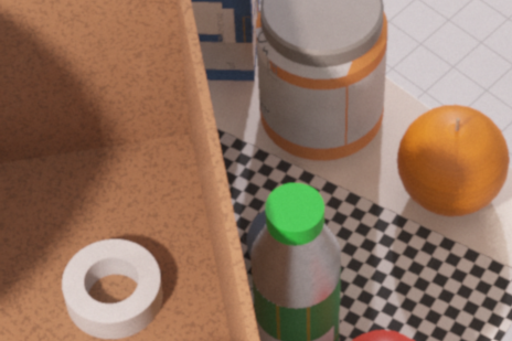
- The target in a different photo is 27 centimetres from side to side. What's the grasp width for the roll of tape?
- 5.6 centimetres
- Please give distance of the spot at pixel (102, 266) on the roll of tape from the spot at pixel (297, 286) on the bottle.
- 16.6 centimetres
